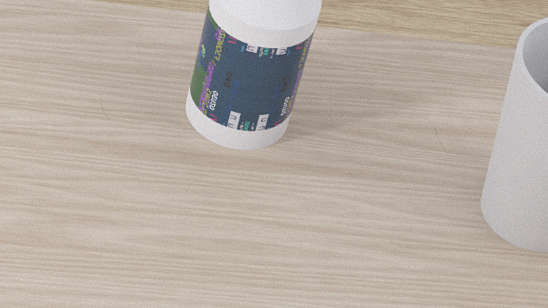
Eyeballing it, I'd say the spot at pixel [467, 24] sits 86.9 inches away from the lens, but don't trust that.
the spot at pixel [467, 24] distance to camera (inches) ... 104.2
